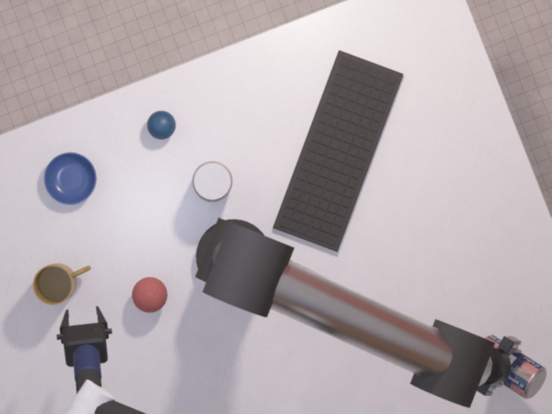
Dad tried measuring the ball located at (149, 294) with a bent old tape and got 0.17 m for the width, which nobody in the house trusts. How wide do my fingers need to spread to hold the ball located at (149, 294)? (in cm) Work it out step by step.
Depth ~ 284.0 cm
Opposite edges: (132, 295), (167, 295)
Size in the image = 167 - 132 = 35 px
Focal length ~ 1540 px
Real size = depth * size in the image / focal length = 284.0 * 35 / 1540 = 6.5 cm
